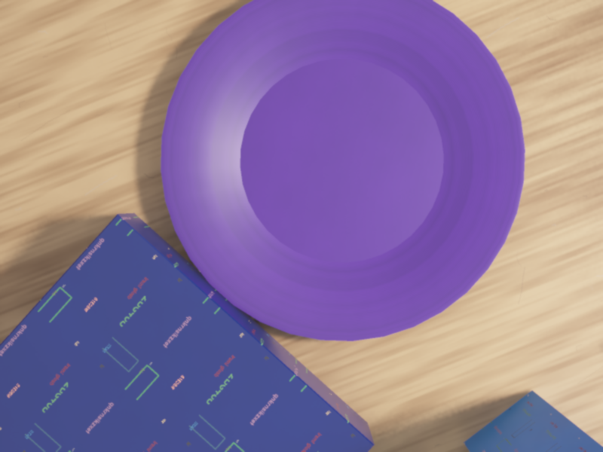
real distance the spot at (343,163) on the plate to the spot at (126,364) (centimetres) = 19
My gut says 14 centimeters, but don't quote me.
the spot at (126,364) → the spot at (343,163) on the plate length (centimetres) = 19
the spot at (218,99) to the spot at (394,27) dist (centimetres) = 12.4
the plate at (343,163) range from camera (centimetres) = 57.5
